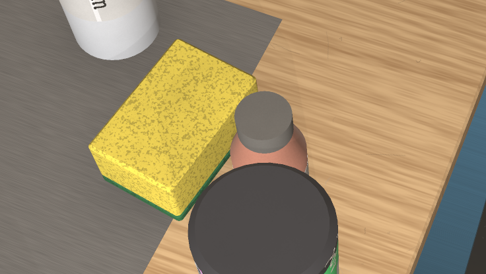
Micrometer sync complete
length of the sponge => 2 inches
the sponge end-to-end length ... 2 inches
